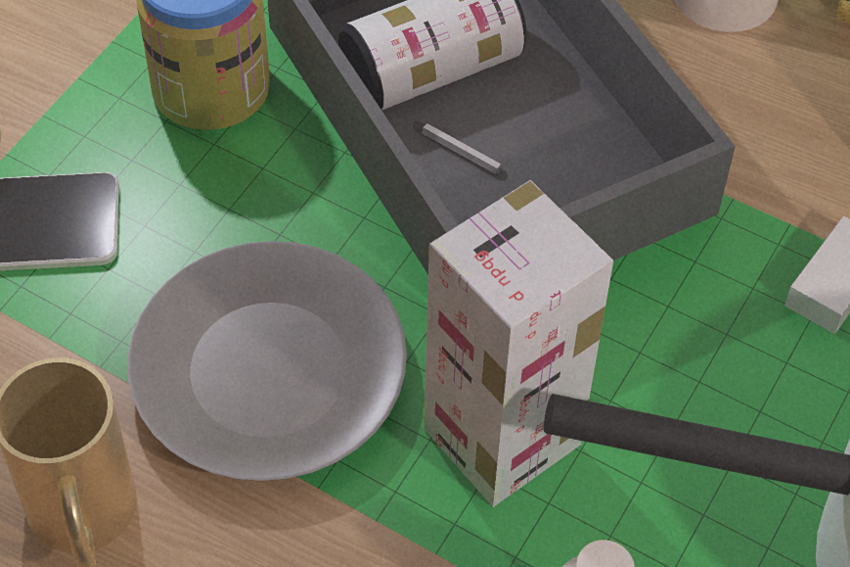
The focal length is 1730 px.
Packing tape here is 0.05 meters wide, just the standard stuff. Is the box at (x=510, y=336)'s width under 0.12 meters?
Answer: Yes
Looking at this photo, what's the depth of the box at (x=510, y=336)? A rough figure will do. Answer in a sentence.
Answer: The box at (x=510, y=336) has a depth from the camera of 0.9 meters.
